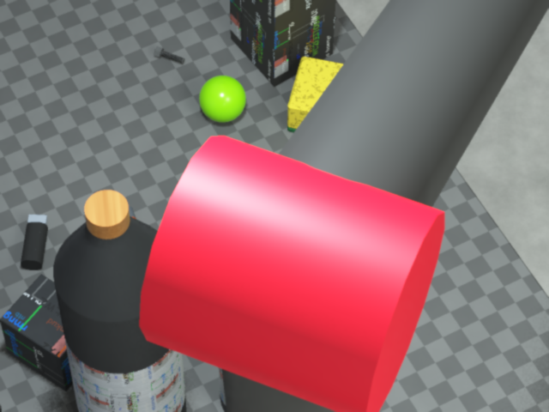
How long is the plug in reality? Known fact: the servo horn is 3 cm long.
around 5 cm

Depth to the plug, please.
around 153 cm

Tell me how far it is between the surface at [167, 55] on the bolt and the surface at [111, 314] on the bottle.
around 48 cm

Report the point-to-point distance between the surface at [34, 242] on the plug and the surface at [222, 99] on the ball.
around 21 cm

